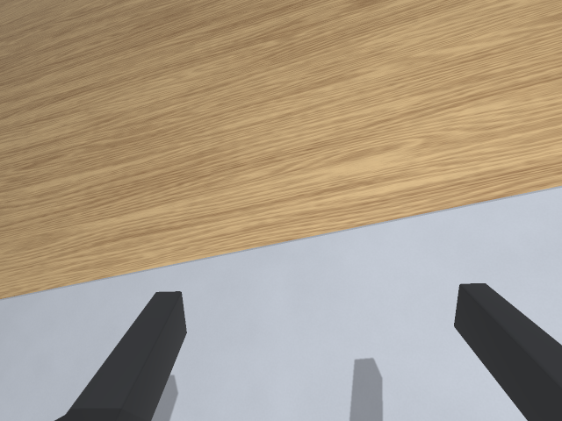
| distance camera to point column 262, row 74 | 147.1 cm |
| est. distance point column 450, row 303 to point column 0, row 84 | 264.2 cm |
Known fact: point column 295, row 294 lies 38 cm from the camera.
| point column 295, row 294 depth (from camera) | 38 cm |
